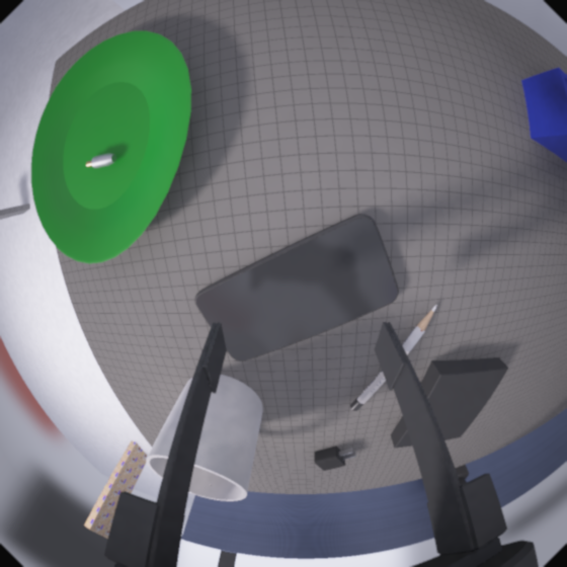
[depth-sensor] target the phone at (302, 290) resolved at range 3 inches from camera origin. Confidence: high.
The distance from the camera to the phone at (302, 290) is 3 inches.
